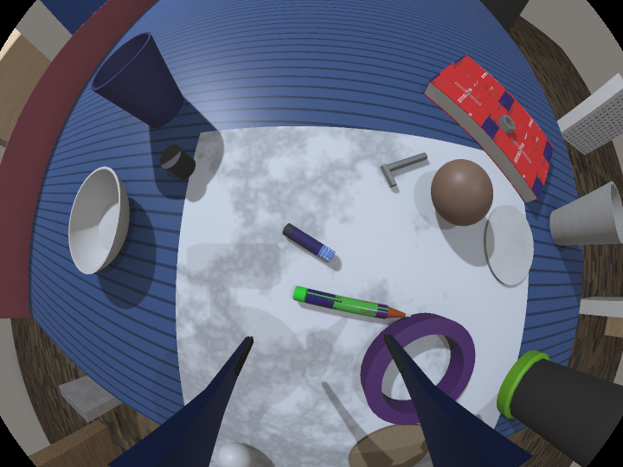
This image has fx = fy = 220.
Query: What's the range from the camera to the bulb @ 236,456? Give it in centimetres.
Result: Around 12.8cm.
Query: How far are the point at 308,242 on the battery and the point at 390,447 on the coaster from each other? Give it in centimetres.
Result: Around 22.9cm.
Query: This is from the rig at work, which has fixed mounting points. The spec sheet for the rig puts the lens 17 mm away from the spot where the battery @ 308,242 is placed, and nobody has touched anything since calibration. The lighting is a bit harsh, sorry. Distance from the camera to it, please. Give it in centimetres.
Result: That 17 mm doesn't fit this picture. I'd estimate 17.2cm.
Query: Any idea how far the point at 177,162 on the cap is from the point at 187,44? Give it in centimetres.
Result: Around 27.5cm.
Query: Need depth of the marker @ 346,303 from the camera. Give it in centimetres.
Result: Around 16.3cm.
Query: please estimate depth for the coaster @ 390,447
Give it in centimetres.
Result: Around 14.5cm.
